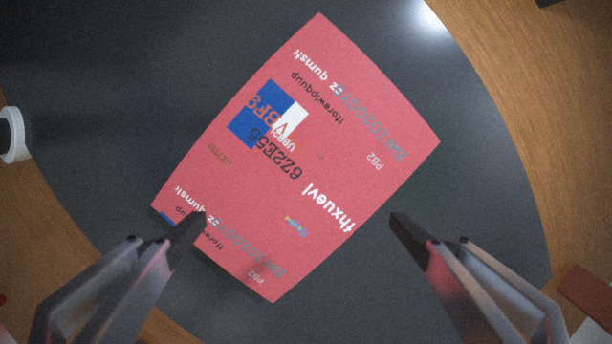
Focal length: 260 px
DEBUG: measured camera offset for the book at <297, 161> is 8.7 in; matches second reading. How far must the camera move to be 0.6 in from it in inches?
8.1
